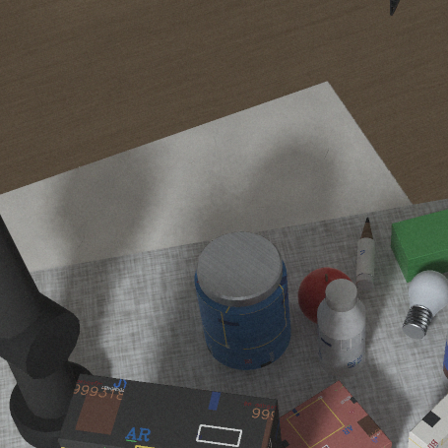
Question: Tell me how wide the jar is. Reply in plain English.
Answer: Maybe 8.5 centimetres.

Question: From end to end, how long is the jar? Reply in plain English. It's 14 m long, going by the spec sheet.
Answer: 14 m can't be right. It looks like about 14.4 centimetres.

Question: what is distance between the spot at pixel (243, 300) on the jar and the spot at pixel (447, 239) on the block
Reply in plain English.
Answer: That's roughly 25.8 centimetres.

